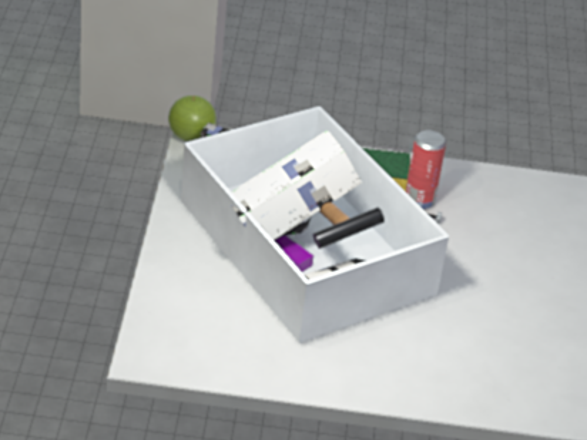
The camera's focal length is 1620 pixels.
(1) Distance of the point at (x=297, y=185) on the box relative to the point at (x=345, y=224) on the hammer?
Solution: 11 centimetres
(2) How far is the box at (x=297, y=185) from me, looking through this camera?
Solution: 251 centimetres
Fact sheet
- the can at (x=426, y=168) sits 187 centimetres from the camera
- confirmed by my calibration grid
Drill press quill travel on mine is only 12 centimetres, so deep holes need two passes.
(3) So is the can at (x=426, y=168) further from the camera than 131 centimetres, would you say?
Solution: yes
